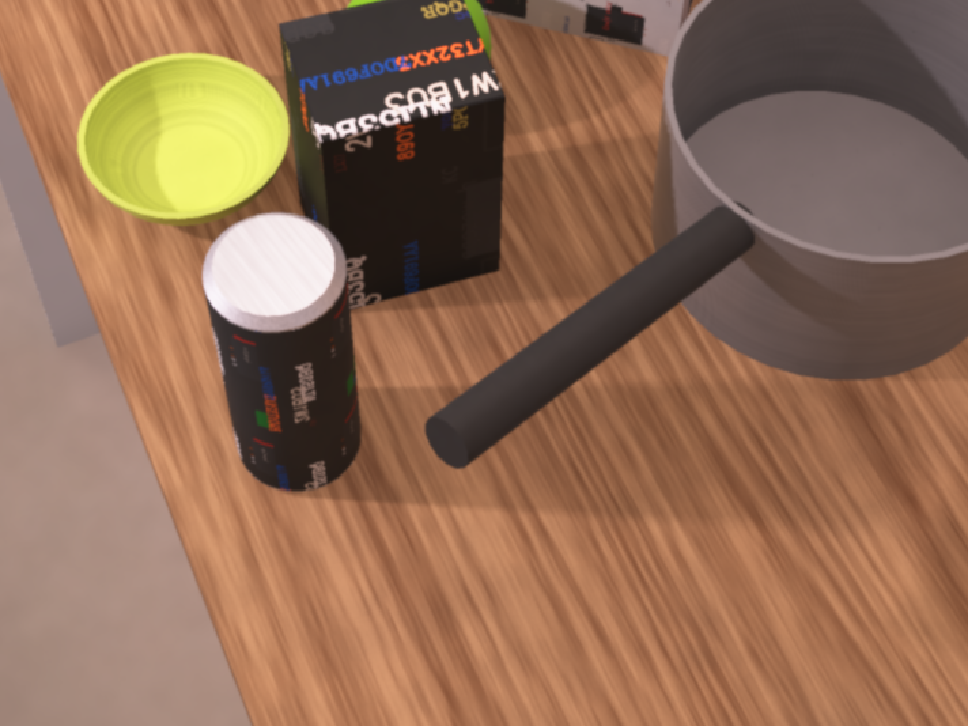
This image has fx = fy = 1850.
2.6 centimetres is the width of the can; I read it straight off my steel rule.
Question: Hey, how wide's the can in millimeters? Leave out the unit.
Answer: 26

